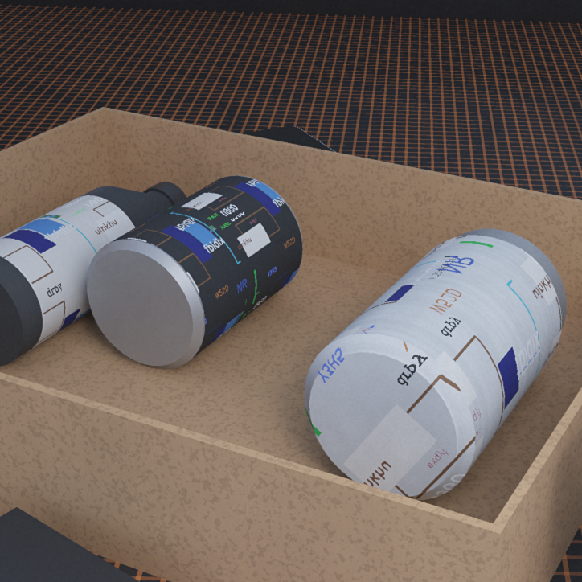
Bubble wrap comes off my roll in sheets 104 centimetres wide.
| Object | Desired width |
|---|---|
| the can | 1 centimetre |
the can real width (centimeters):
7
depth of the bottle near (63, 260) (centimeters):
64
